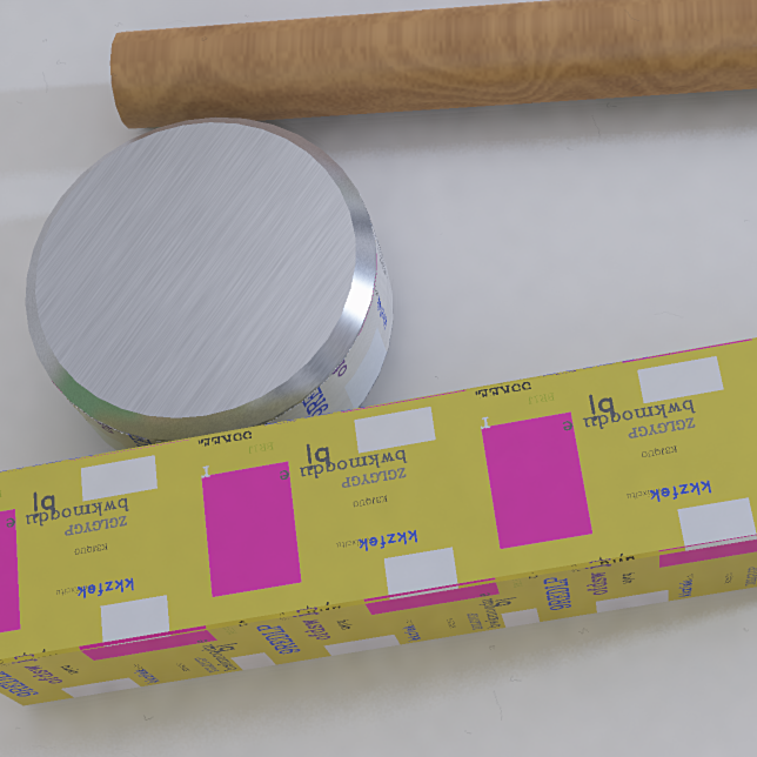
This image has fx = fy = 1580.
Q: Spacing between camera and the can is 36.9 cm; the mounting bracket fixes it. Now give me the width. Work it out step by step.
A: Distance = 36.9 cm, as given
Edge pixels: (26, 307), (379, 245)
Apparent size = √((379 - 26)² + (307 - 245)²) = 358 px
Actual size = distance · apparent size / focal length = 36.9 · 358 / 1580 = 8.4 cm
